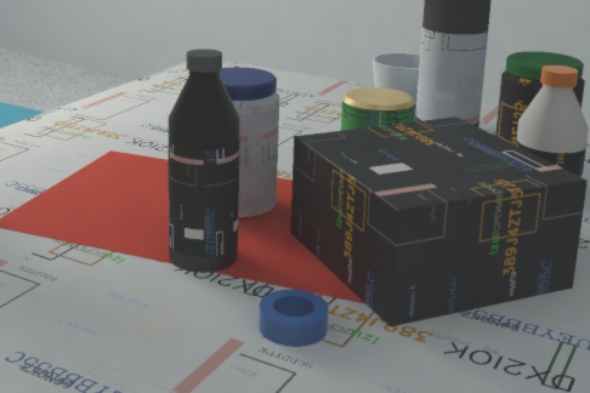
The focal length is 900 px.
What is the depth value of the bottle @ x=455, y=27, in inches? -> 40.3 in
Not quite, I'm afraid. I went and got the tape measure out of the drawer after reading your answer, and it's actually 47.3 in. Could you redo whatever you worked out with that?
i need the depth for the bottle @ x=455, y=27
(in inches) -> 47.3 in
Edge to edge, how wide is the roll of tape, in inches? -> 2.4 in
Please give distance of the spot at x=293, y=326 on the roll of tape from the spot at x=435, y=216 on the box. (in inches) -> 6.3 in
